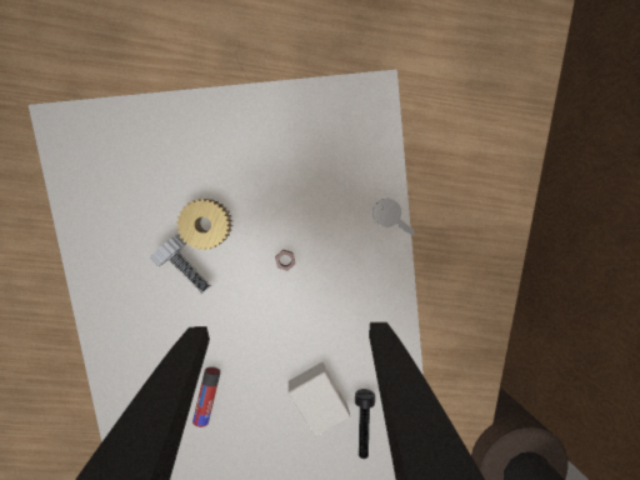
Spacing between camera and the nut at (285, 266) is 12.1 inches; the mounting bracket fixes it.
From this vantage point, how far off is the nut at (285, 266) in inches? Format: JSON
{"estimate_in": 12.1}
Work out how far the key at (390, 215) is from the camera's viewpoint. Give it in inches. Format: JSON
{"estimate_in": 12.4}
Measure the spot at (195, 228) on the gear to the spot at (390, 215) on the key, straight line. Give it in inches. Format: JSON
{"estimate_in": 6.5}
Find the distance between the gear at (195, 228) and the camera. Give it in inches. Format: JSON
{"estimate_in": 11.3}
